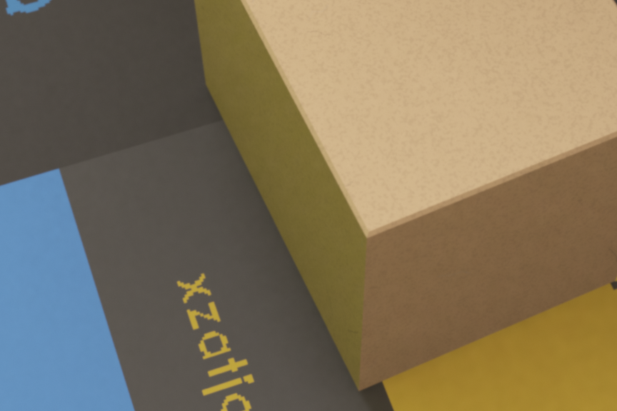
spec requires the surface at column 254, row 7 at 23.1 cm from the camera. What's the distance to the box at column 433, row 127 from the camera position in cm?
29.1 cm
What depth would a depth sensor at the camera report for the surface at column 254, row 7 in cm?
30.6 cm
